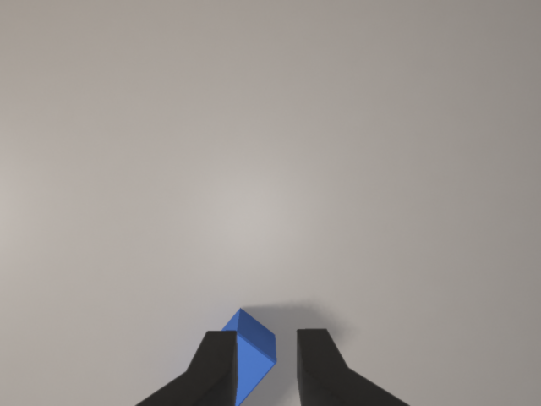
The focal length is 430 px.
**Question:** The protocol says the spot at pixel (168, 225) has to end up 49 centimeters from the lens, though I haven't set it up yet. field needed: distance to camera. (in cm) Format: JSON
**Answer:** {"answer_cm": 39}

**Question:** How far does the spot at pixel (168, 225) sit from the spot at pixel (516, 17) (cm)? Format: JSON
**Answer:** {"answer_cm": 35}

